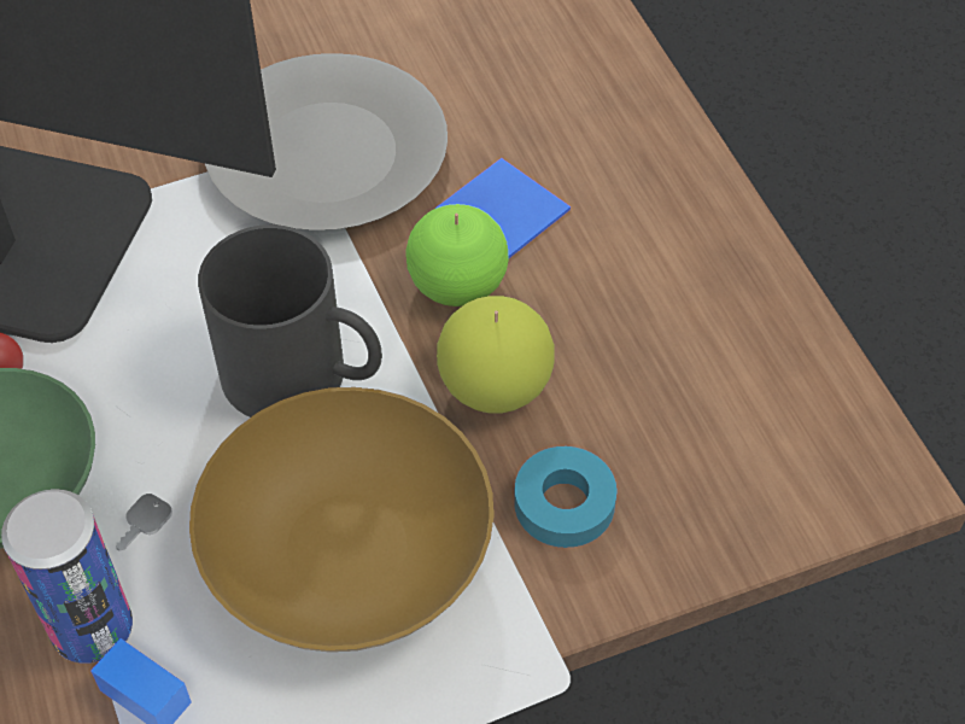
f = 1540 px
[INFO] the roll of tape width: 68 millimetres.
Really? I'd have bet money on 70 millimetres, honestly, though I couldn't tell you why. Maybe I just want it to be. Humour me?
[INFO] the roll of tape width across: 68 millimetres.
